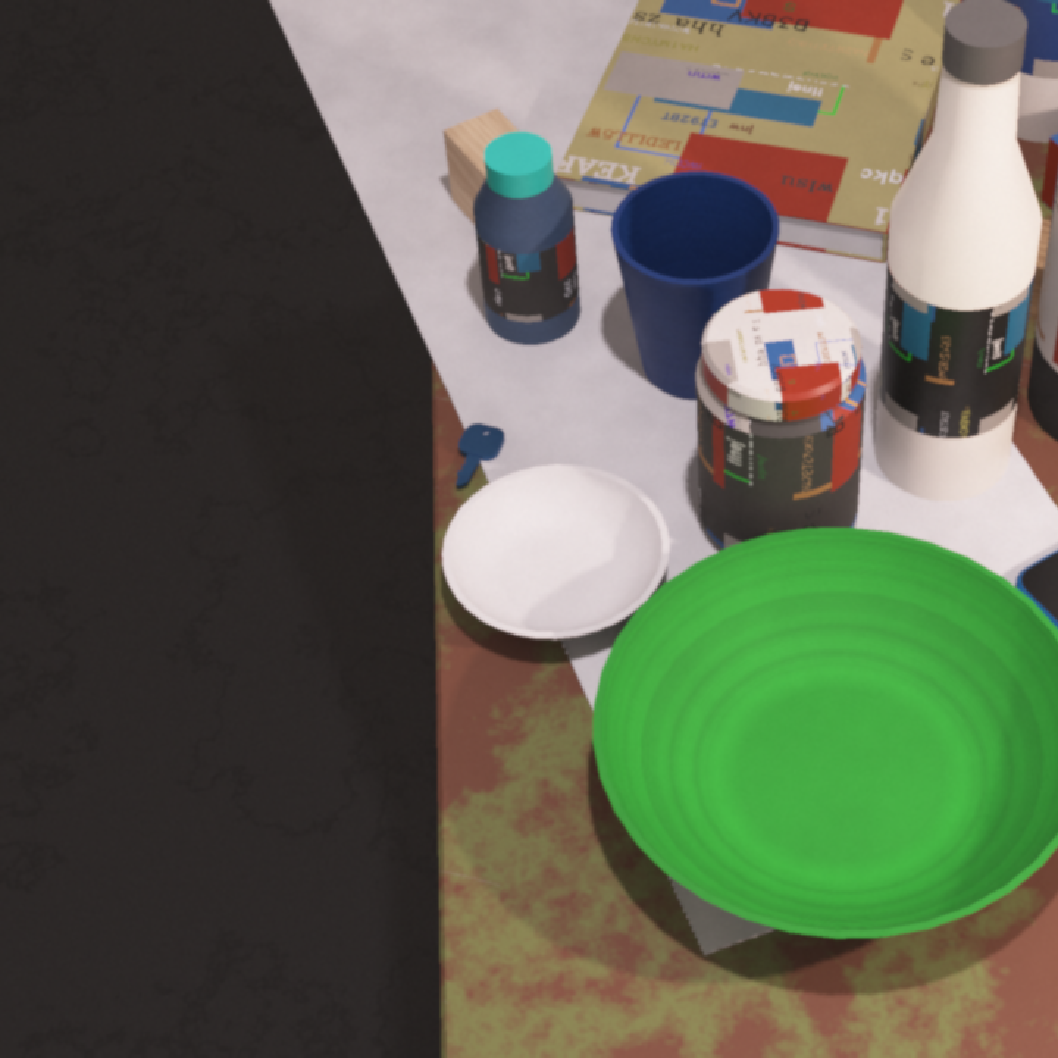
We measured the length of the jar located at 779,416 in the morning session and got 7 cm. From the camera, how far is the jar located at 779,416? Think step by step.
Physical span = 7.0 cm (your figure)
Edge pixels: (779, 289), (784, 530)
Span in pixels = sqrt((784 - 779)**2 + (530 - 289)**2) = 241 px
Focal length ~ 2200 px
Distance from the camera = focal length * physical span / span in pixels = 2200 * 7.0 / 241 = 63.9 cm
